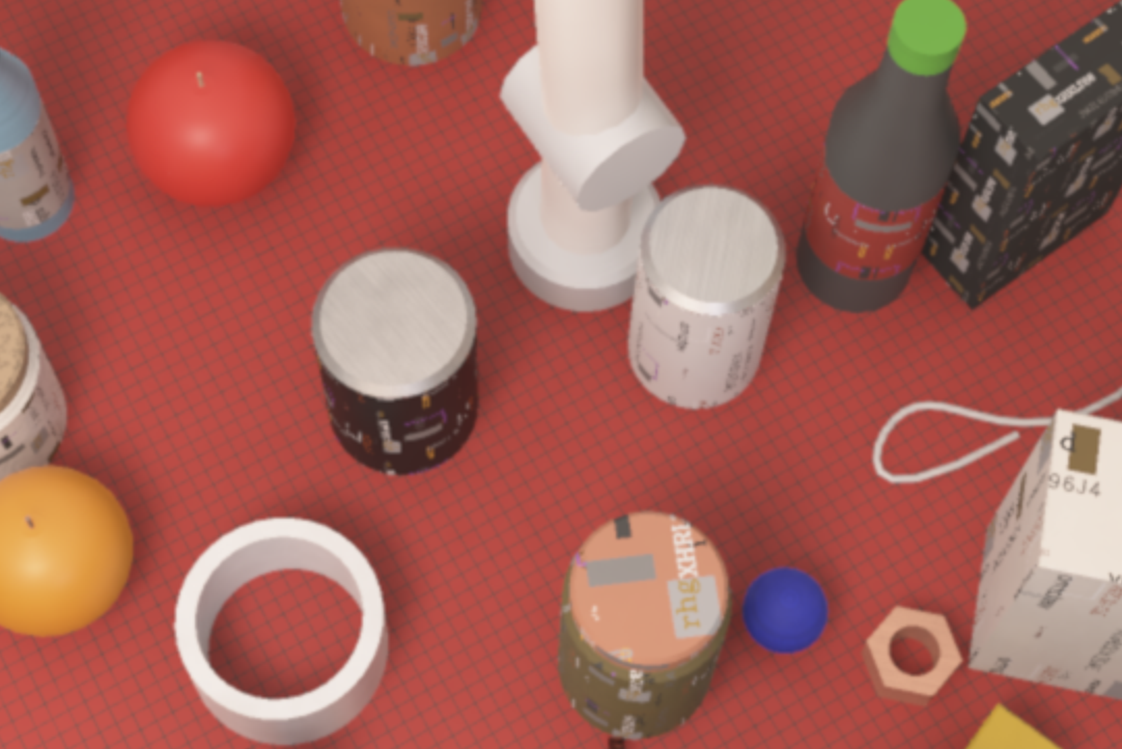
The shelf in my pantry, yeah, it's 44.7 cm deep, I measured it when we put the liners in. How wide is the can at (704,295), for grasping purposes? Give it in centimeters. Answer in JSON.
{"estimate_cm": 6.2}
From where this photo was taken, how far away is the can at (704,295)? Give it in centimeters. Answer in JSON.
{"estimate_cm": 101.3}
